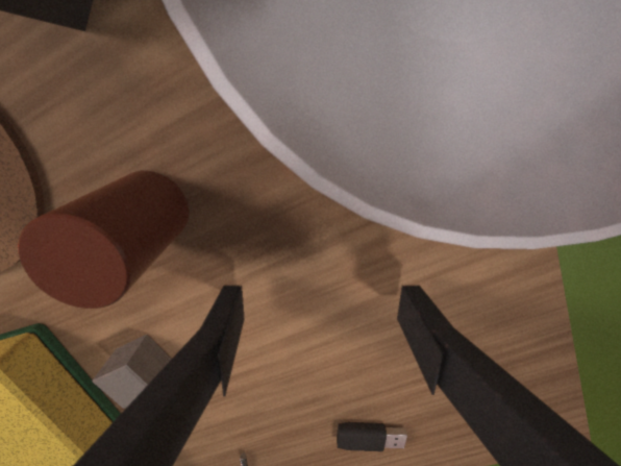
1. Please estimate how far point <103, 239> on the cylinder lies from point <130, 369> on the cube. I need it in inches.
3.4
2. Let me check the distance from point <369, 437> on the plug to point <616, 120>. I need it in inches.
7
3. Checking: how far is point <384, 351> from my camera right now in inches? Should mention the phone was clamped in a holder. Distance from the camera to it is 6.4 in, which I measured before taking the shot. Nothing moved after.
6.4
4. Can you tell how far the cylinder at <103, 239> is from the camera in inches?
3.3
